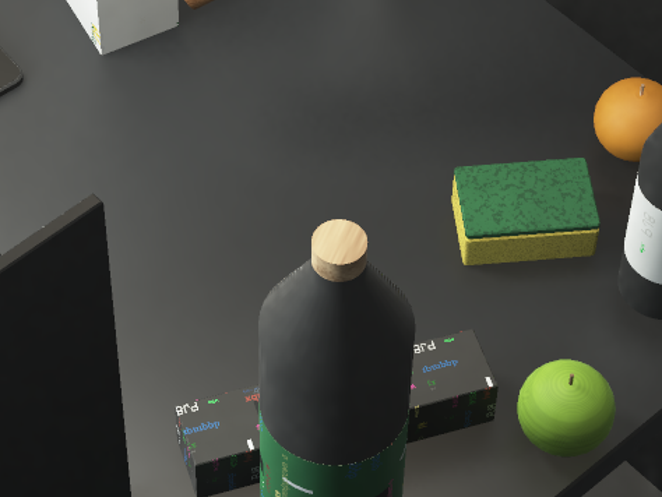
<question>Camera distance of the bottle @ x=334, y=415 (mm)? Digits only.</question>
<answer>1326</answer>
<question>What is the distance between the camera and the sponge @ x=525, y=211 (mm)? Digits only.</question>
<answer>1629</answer>
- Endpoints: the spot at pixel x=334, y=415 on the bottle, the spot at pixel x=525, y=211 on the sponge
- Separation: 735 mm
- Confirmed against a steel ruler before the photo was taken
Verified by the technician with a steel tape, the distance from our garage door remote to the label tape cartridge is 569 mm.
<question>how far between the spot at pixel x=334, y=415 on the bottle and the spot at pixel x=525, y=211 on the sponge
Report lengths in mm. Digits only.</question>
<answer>735</answer>
